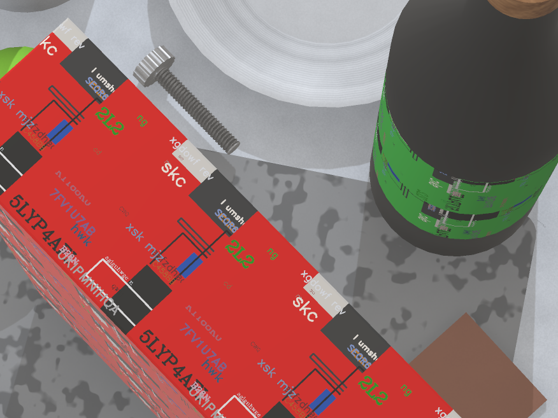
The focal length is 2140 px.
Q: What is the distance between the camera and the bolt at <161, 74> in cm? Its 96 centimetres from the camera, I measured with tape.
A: 96 centimetres.
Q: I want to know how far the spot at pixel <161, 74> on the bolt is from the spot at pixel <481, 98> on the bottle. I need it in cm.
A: 24.9 centimetres.
